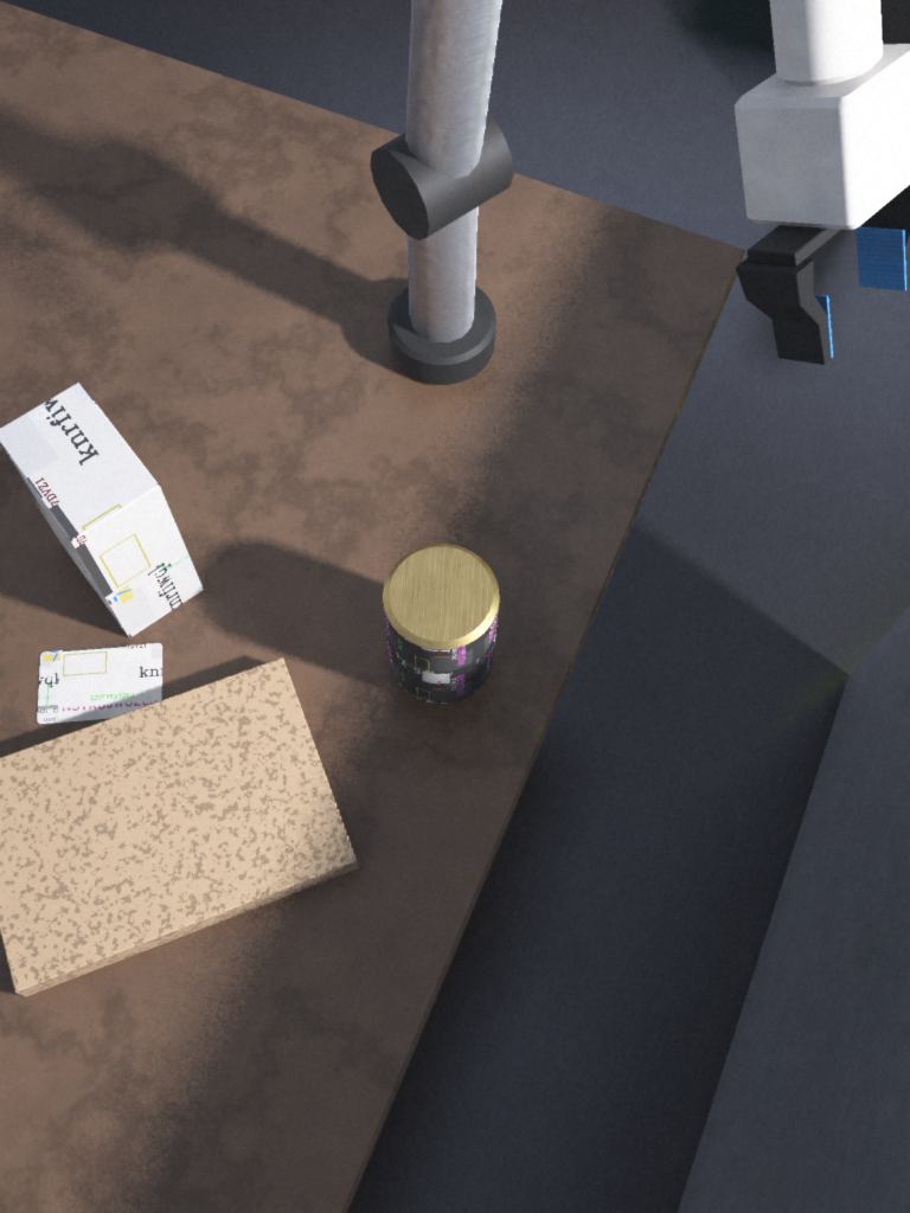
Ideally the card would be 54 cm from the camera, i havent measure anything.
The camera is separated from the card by 87.9 cm.
